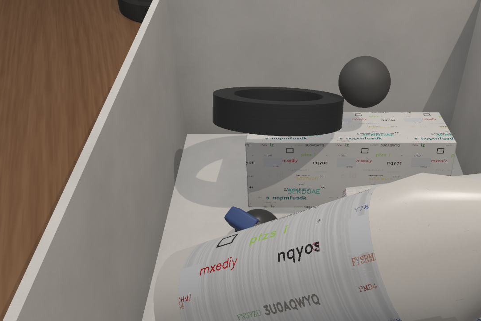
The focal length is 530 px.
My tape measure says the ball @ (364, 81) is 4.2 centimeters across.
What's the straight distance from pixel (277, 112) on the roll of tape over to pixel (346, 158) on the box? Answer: 9.4 centimeters
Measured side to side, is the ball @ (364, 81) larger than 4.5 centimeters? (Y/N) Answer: N
